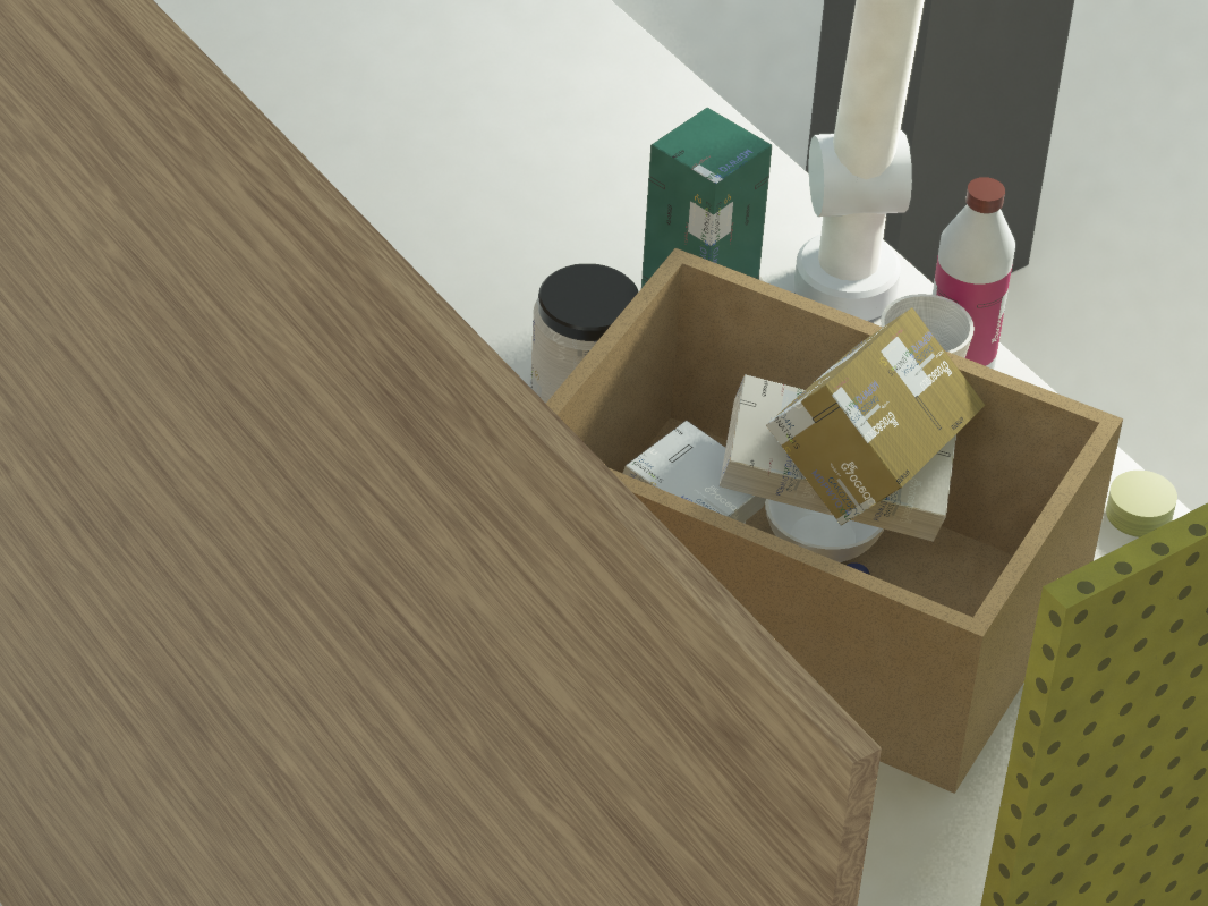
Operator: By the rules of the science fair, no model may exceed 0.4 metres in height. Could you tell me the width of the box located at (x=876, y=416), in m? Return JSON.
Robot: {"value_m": 0.1}
